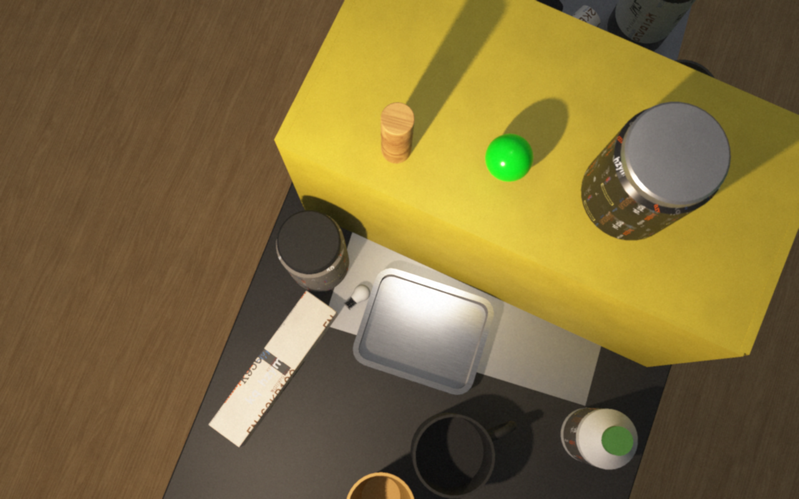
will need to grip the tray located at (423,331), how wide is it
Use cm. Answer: 14.7
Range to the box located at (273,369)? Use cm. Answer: 99.9
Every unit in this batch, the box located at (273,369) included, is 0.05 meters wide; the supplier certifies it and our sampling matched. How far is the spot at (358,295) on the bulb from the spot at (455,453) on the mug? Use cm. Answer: 23.6
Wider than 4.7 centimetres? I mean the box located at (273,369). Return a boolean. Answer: True
